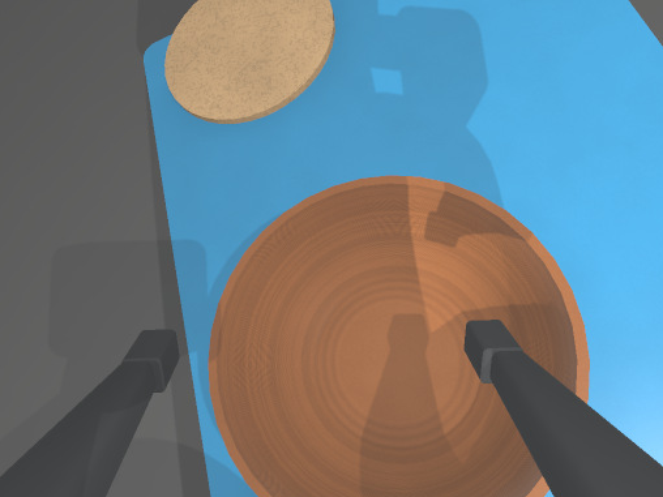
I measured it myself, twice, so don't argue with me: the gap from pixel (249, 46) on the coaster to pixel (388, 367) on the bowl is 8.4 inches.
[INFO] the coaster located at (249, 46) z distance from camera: 11.9 inches
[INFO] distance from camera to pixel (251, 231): 10.4 inches
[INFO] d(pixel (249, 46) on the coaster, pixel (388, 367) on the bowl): 8.4 inches
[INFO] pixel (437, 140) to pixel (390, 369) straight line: 4.7 inches
